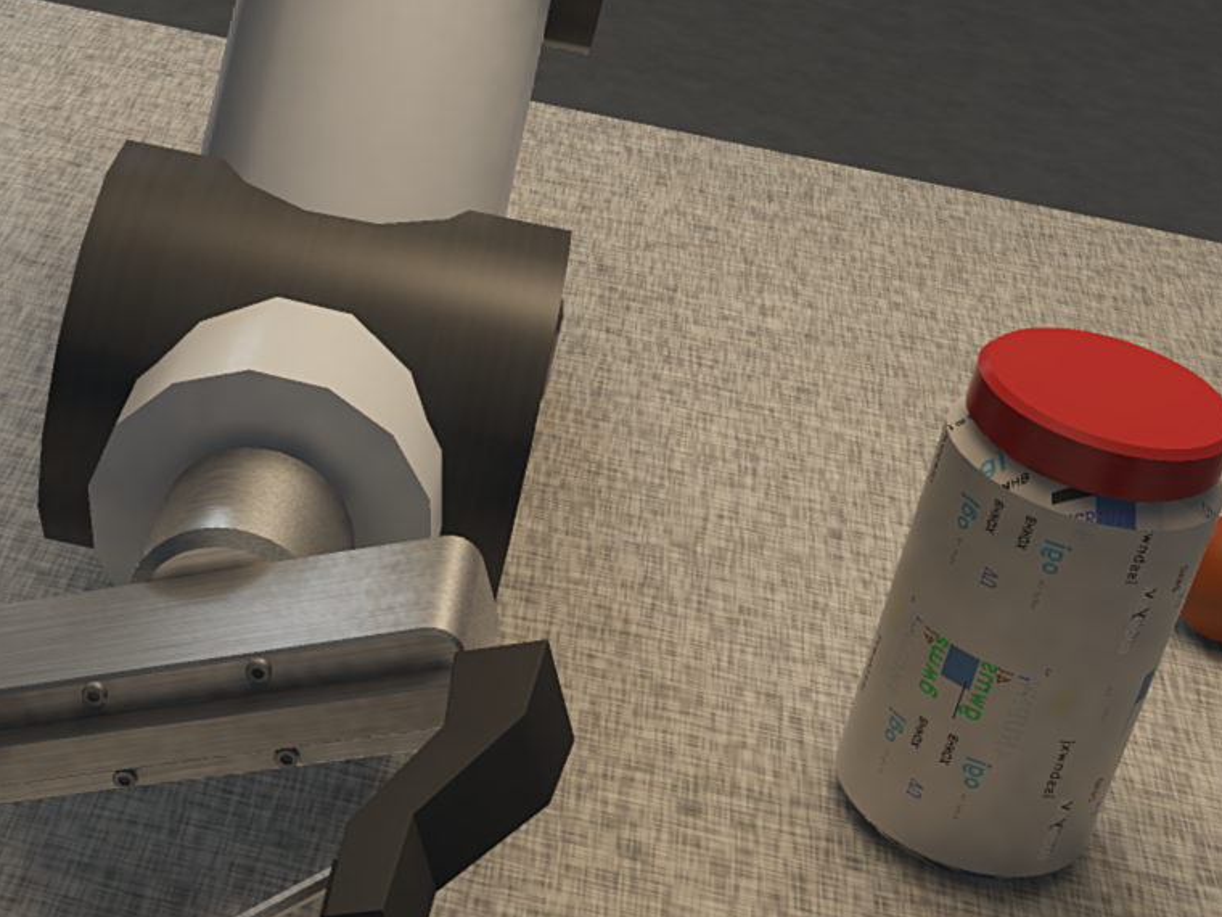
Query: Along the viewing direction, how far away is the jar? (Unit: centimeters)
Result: 58.7
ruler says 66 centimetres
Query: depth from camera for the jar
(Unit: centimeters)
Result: 66
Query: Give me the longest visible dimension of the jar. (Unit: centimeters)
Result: 16.1
